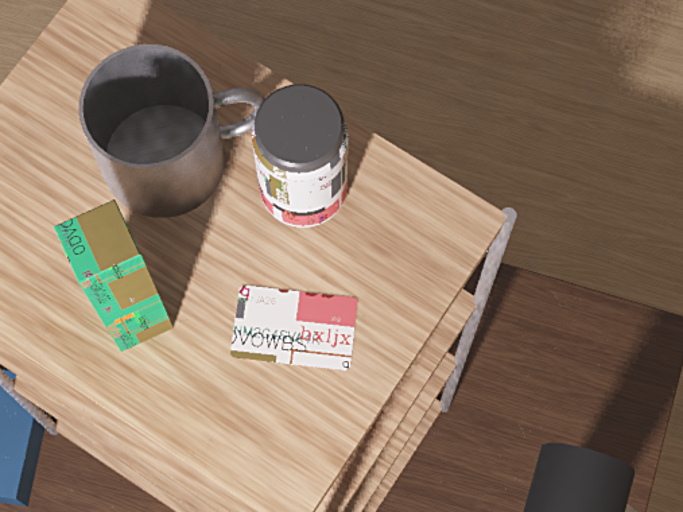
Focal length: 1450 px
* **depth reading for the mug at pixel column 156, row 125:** 108.4 cm
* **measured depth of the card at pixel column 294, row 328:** 104.1 cm
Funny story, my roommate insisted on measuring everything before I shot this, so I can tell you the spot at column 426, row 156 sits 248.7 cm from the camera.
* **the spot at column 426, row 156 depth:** 248.7 cm
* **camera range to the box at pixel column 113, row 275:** 88.5 cm
